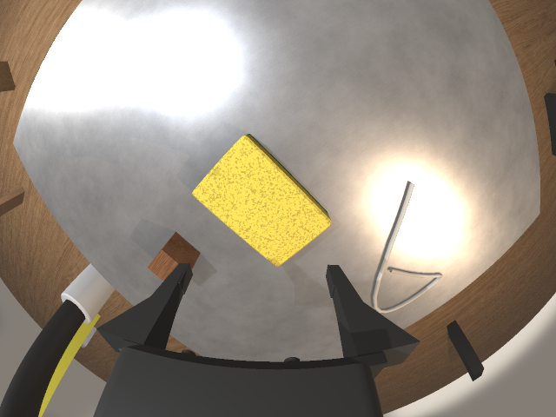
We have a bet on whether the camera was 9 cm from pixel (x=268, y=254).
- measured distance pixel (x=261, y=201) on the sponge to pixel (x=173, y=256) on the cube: 11 cm.
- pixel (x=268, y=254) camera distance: 22 cm.
